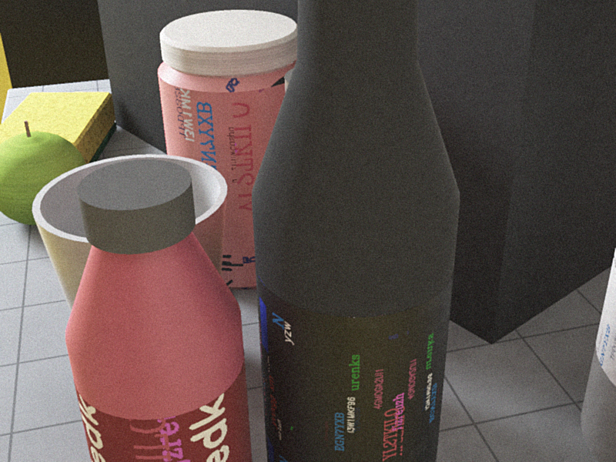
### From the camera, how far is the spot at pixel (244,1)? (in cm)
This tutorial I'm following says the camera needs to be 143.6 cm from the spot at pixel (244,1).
The range from the camera to the spot at pixel (244,1) is 44.5 cm.

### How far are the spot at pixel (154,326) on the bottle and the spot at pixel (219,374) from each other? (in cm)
The distance from the spot at pixel (154,326) on the bottle to the spot at pixel (219,374) is 2.6 cm.

